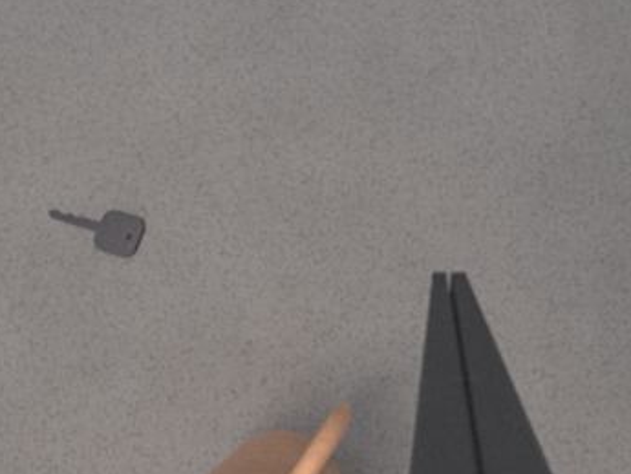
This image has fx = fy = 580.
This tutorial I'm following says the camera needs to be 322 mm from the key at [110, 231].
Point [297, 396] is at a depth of 350 mm.
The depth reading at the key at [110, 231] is 374 mm.
